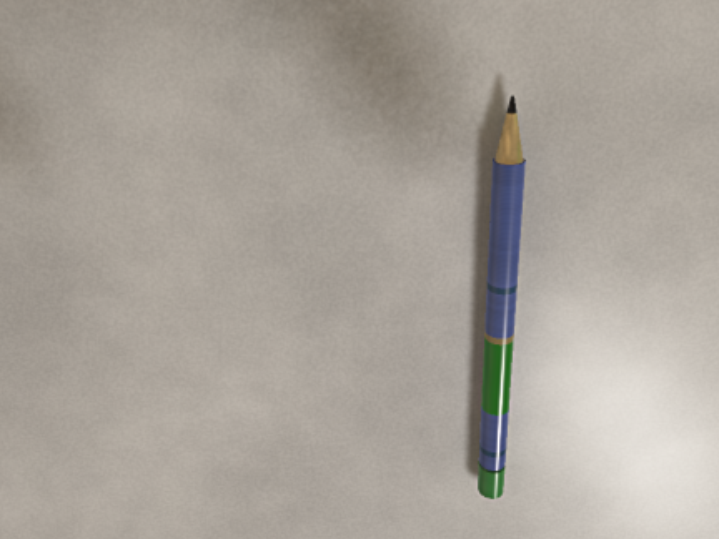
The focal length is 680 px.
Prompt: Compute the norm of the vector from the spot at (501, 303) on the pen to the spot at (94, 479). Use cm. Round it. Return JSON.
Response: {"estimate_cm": 13}

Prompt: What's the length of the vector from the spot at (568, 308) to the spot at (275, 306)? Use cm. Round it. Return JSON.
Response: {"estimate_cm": 7}

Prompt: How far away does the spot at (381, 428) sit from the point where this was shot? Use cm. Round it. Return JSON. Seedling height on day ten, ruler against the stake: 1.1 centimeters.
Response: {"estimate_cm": 19}

